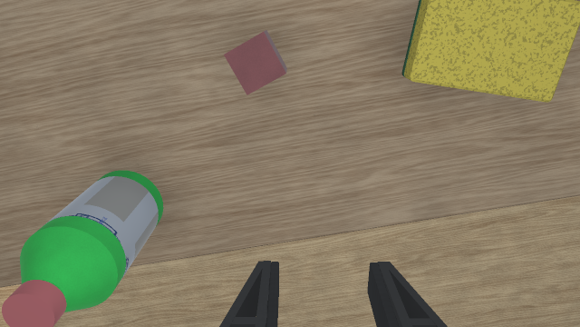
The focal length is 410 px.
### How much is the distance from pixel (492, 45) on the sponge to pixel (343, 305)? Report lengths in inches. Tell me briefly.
About 42.9 in apart.

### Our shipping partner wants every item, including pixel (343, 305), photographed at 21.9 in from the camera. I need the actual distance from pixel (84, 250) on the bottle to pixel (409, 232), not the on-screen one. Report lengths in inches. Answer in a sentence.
My estimate is 40.5 in.

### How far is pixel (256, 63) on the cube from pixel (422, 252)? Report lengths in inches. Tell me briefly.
40.7 in

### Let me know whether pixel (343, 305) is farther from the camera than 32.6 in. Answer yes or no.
Yes.

